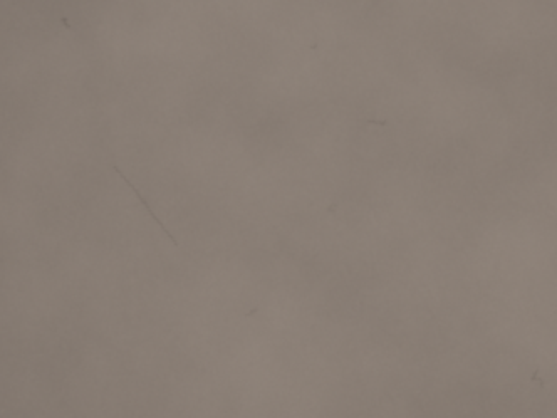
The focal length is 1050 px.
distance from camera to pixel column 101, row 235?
The depth is 0.293 meters.
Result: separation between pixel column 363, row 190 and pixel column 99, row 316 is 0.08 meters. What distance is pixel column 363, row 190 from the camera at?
Depth: 0.289 meters.
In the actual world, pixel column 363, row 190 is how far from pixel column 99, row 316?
Straight line: 0.08 meters.
